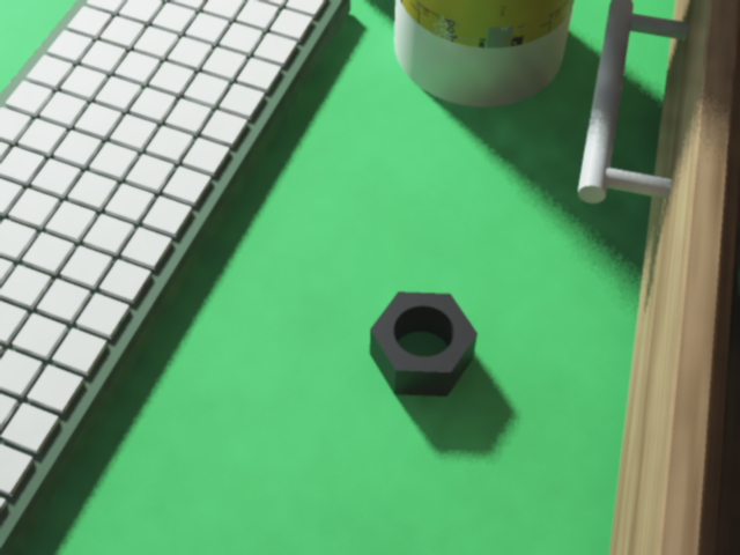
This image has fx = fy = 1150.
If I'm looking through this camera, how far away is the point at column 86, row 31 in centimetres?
57.5 cm

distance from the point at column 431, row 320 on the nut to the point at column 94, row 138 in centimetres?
18.3 cm

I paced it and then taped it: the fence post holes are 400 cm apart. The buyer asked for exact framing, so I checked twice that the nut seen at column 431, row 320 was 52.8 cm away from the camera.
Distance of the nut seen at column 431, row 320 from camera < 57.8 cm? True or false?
true

